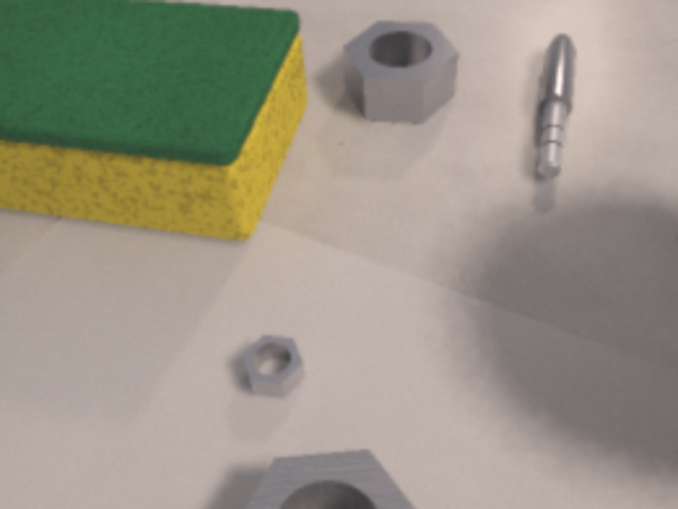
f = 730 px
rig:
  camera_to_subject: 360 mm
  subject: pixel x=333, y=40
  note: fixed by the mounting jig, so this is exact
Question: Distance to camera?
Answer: That's 360 mm.

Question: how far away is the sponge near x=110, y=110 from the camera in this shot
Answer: Depth: 254 mm.

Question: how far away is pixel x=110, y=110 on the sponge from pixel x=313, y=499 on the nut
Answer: Straight line: 151 mm.

